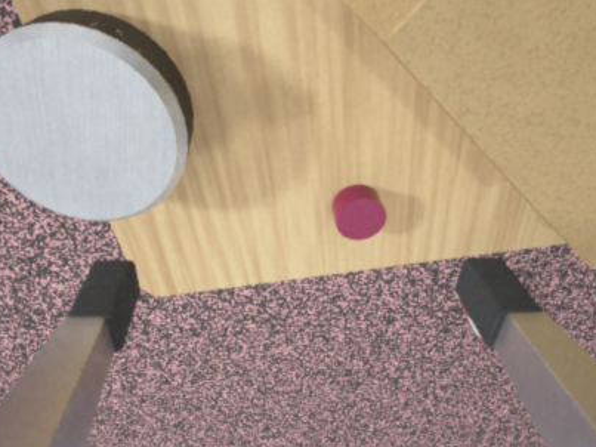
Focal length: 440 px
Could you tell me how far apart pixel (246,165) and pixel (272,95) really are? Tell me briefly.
I'd say 3.8 cm.
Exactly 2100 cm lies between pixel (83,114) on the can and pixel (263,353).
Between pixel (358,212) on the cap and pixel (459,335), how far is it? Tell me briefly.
About 15 cm apart.
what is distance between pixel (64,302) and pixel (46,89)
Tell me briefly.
It's about 15.7 cm.
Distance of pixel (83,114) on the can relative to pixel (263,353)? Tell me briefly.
That 2100 cm doesn't fit this picture. I'd estimate 20.9 cm.
